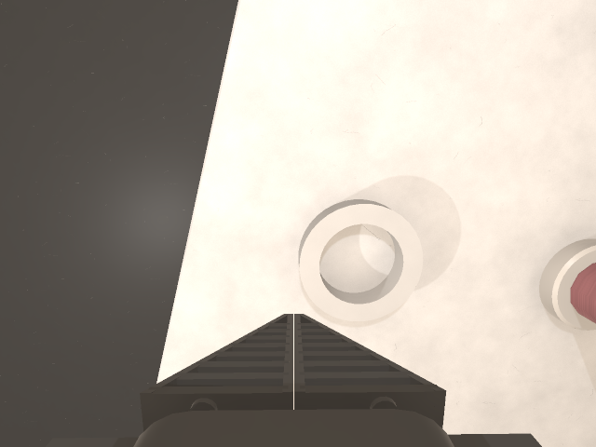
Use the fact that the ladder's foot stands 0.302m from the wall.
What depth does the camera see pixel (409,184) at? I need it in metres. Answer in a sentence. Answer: It's 0.316m away.
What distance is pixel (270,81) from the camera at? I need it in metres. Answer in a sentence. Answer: It's 0.29m away.
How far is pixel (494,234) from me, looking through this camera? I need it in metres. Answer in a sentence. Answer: It's about 0.33m away.
